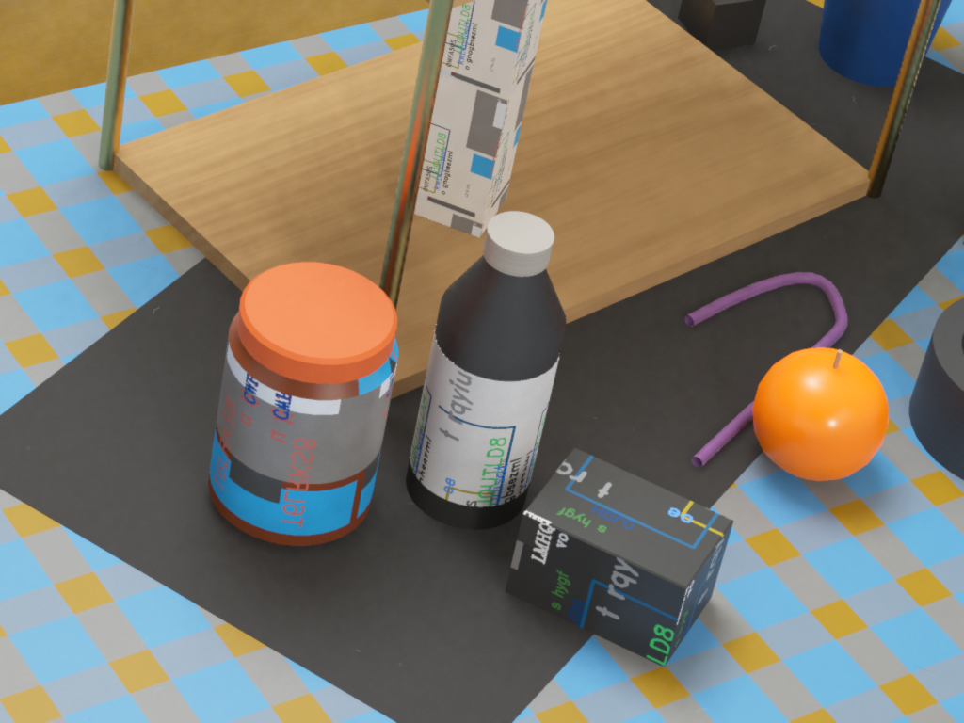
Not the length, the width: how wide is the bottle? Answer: approx. 0.06 m
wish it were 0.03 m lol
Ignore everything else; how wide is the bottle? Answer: approx. 0.06 m
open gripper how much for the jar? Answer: approx. 0.07 m
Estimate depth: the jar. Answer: approx. 1.32 m
